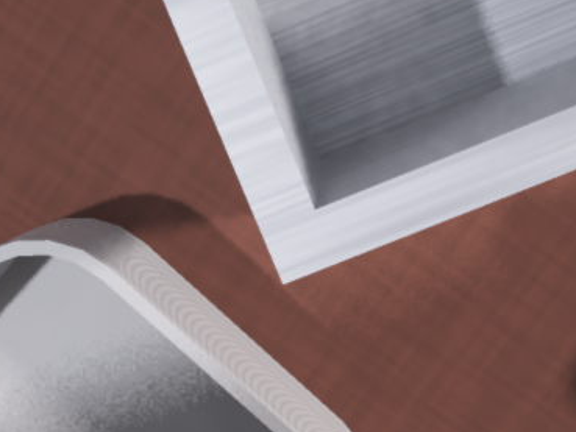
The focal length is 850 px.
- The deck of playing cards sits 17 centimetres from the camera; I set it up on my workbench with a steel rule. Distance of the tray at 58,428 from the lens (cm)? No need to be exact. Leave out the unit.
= 19
